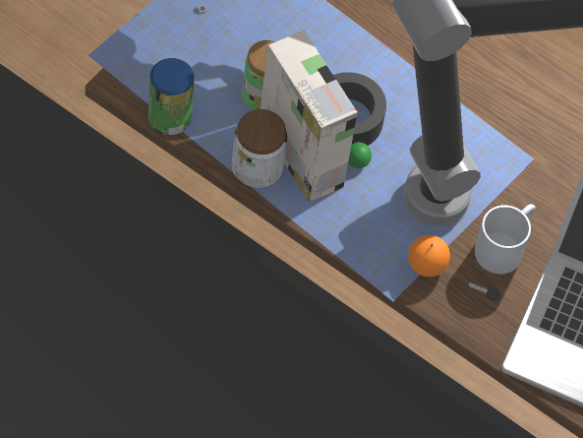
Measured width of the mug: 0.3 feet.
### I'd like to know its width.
0.3 feet.

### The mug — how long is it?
Roughly 0.4 feet.

